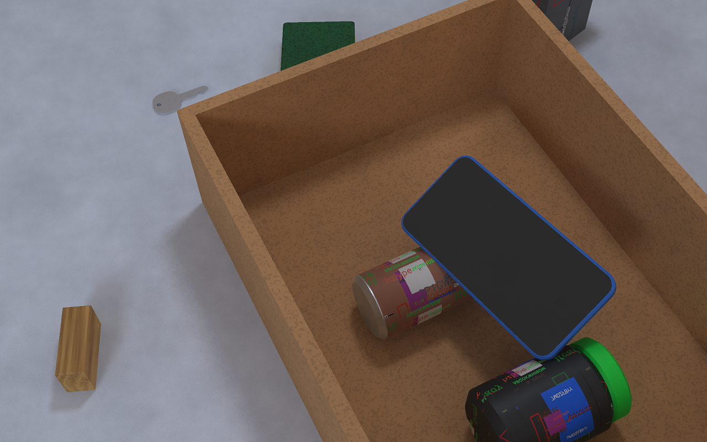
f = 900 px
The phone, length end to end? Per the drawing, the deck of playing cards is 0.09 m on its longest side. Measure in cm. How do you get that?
Depth ≈ 65.1 cm
Edges: (434, 182), (583, 326)
Apparent size = √((583 − 434)² + (326 − 182)²) = 207 px
True size = depth × apparent size / focal length = 65.1 × 207 / 900 = 15.0 cm
